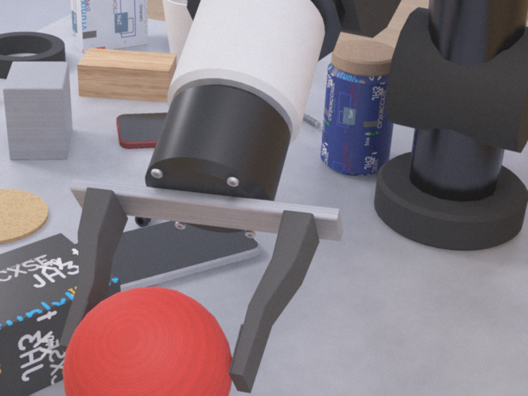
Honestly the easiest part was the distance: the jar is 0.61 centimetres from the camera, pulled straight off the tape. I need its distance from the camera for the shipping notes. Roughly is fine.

That 0.61 centimetres doesn't fit this picture. I'd estimate 87 centimetres.

